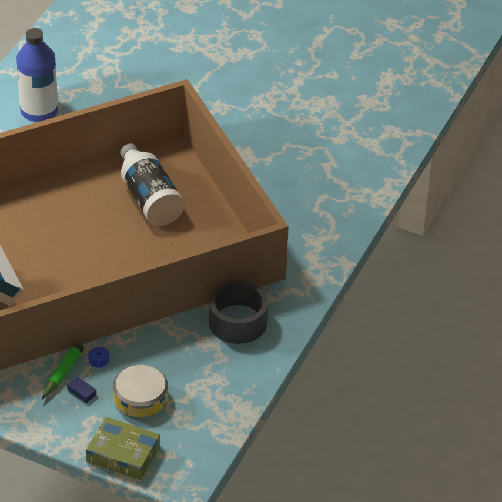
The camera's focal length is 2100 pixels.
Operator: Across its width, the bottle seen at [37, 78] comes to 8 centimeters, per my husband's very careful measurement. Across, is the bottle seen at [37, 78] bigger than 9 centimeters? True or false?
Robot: false
